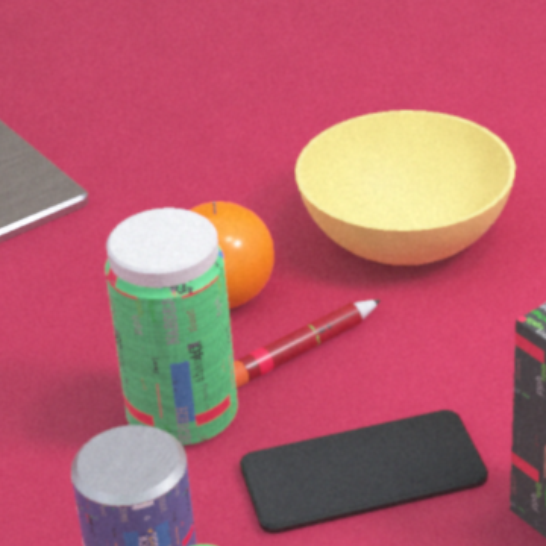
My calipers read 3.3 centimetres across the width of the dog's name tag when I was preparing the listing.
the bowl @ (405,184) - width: 16.5 centimetres.
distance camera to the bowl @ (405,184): 136.7 centimetres.
